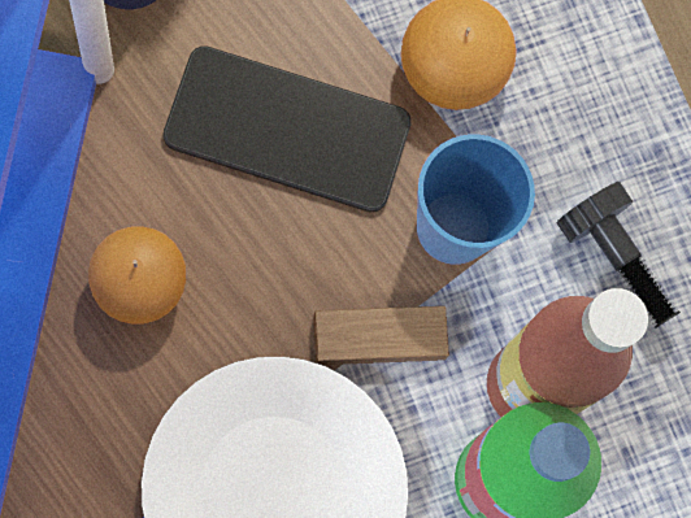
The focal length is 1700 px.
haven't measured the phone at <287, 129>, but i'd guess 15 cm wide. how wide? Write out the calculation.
Depth ≈ 111.0 cm
Edge pixels: (270, 181), (303, 77)
Size in pixels = √((303 − 270)² + (181 − 77)²) = 109 px
Physical size = depth × size in pixels / focal length = 111.0 × 109 / 1700 = 7.1 cm
